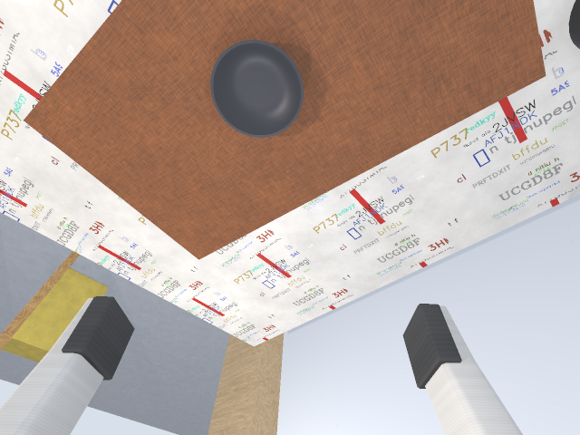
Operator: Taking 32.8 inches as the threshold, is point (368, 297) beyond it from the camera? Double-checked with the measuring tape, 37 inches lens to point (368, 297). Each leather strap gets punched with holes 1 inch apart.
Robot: Yes.
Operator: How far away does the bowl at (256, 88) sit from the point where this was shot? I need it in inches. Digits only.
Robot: 17.7
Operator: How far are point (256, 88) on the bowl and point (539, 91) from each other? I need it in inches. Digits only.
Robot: 16.6
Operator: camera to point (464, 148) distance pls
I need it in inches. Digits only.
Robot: 19.7
